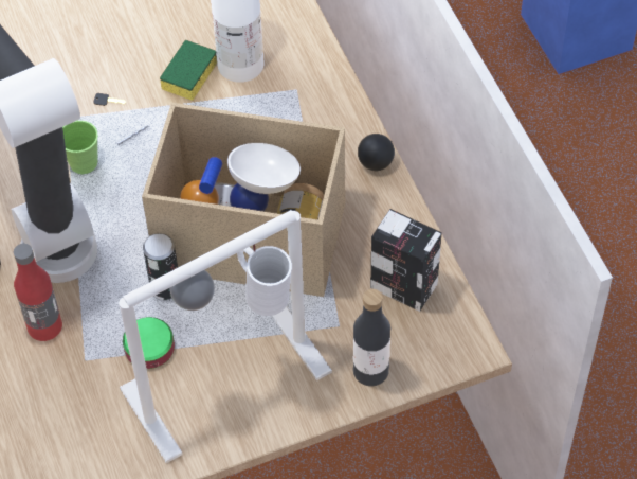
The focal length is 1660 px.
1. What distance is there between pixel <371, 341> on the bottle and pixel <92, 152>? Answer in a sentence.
Between pixel <371, 341> on the bottle and pixel <92, 152>, the distance is 66 cm.
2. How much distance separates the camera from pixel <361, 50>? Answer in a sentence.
The z-distance from the camera to pixel <361, 50> is 356 cm.
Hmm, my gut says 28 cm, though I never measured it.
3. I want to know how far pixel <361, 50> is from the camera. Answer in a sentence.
The camera sees pixel <361, 50> at a depth of 356 cm.
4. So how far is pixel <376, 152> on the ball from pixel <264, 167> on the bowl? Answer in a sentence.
From pixel <376, 152> on the ball to pixel <264, 167> on the bowl it is 23 cm.
